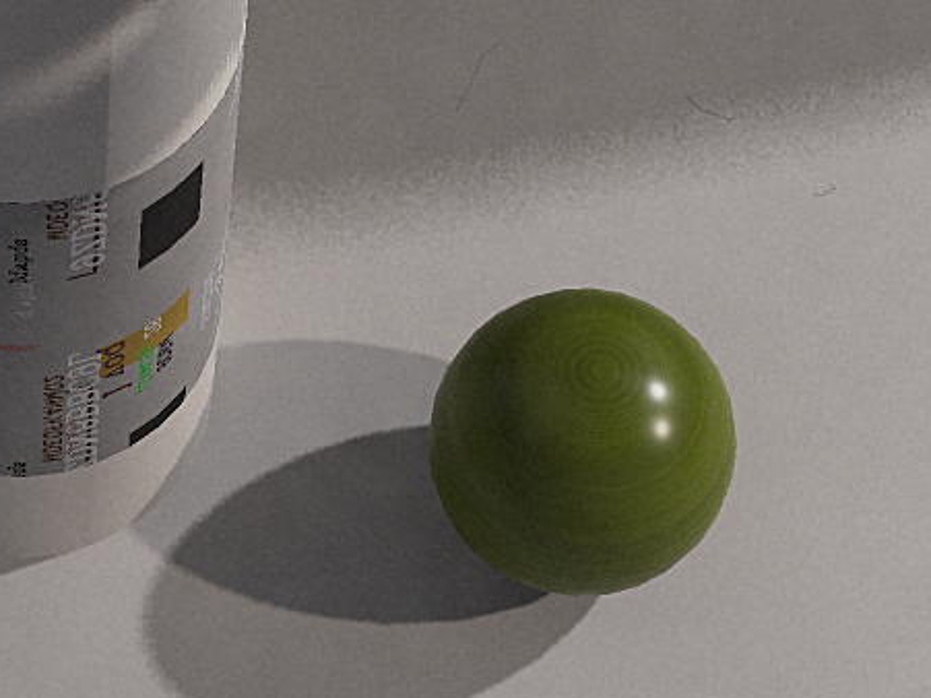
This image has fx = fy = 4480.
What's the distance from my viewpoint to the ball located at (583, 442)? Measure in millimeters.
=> 936 mm.
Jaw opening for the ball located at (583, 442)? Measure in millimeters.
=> 66 mm.
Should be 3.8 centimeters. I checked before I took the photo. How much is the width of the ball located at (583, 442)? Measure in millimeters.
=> 38 mm.
